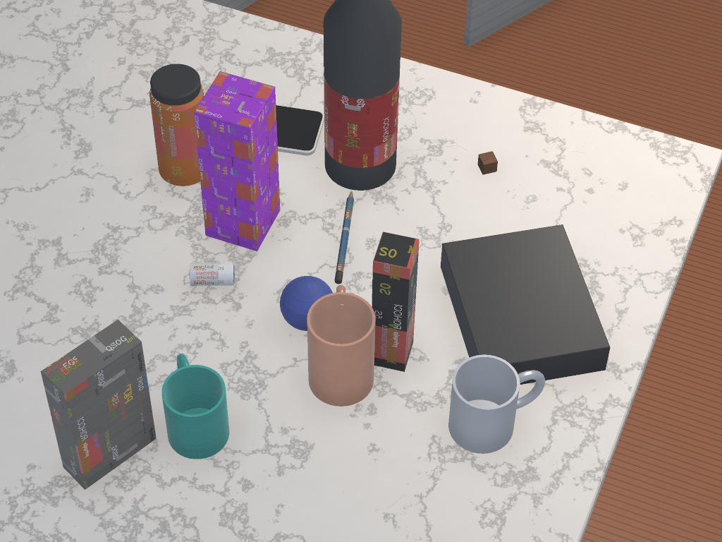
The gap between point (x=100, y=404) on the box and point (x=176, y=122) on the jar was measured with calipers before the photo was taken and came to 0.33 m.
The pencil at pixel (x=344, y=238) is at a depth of 1.59 m.
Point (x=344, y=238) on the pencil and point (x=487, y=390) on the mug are 0.23 m apart.
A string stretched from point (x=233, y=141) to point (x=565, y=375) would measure 0.37 m.
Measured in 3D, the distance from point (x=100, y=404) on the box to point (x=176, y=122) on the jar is 0.33 m.
